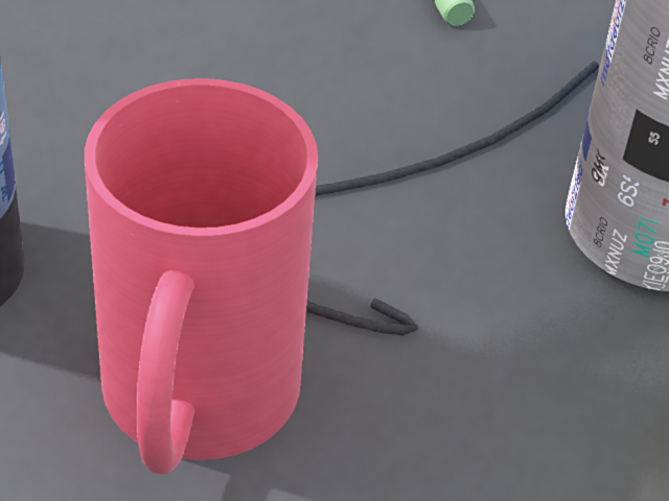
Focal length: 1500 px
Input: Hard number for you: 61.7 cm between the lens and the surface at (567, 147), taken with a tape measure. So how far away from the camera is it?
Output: 61.7 cm
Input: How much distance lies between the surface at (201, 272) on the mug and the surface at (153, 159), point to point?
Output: 6.5 cm
